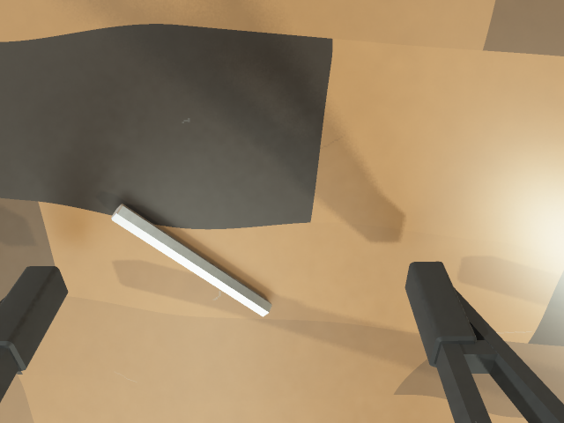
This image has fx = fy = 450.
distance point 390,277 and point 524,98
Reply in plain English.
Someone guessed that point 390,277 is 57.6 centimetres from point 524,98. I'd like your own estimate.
Between point 390,277 and point 524,98, the distance is 4.3 centimetres.
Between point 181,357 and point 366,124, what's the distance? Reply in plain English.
A straight line from point 181,357 to point 366,124 would be 7.5 centimetres long.
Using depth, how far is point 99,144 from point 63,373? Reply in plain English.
In the real scene, point 99,144 and point 63,373 are separated by 7.1 centimetres, point to point.
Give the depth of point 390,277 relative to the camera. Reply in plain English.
The camera sees point 390,277 at a depth of 9.6 centimetres.
